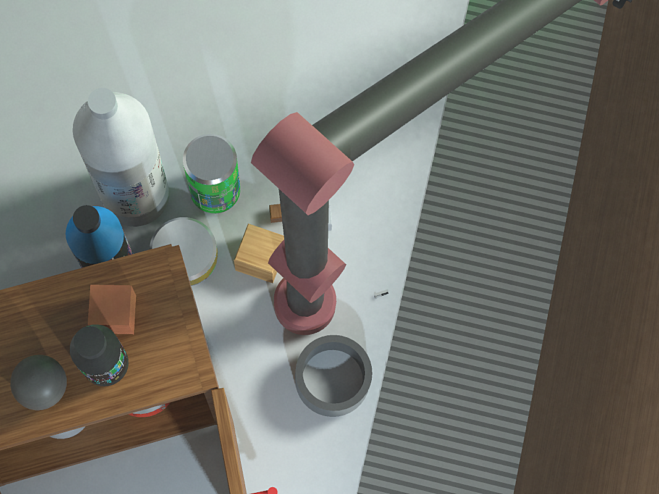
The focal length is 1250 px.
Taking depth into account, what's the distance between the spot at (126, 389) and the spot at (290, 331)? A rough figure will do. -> 0.3 meters
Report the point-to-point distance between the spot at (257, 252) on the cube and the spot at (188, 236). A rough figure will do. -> 0.1 meters
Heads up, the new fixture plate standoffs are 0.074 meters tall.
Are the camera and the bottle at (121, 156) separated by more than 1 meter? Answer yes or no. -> yes
